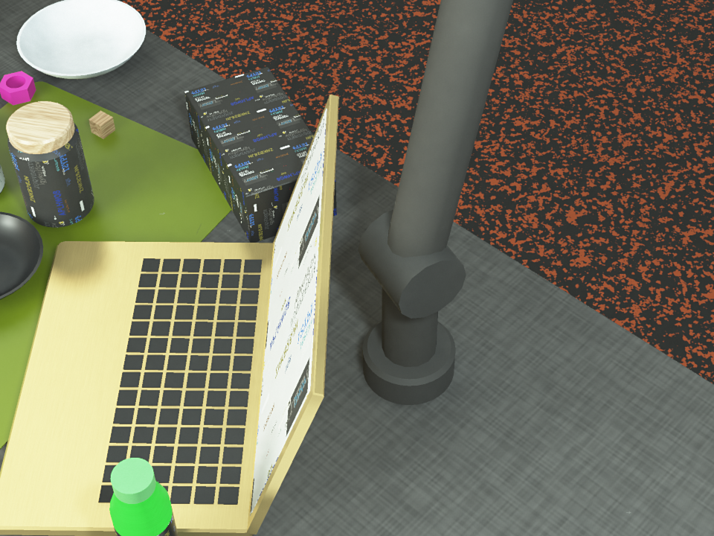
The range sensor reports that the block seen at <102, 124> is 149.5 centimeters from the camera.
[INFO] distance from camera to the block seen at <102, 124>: 149.5 centimeters
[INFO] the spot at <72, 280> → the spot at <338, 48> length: 195 centimeters
